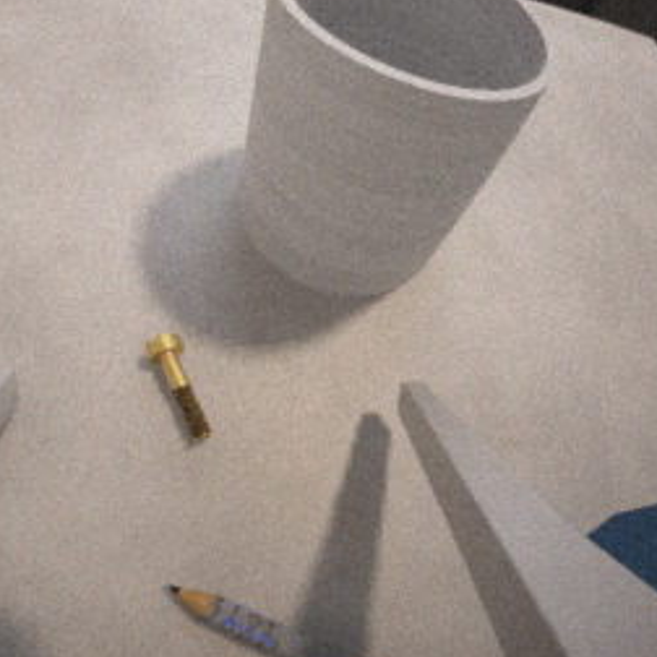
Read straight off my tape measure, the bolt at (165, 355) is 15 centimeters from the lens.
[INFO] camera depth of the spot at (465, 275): 20 centimeters
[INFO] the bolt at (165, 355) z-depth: 15 centimeters
